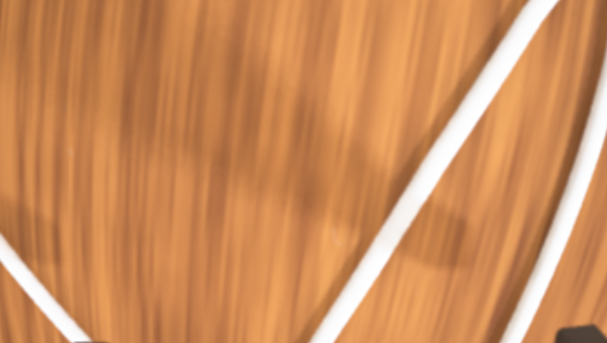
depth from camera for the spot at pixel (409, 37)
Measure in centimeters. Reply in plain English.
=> 11.5 cm, roughly.
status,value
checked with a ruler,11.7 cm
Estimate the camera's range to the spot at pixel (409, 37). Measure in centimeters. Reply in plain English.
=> The answer is 11.7 cm.
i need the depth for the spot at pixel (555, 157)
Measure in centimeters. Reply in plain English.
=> The camera is 12 cm from the spot at pixel (555, 157).
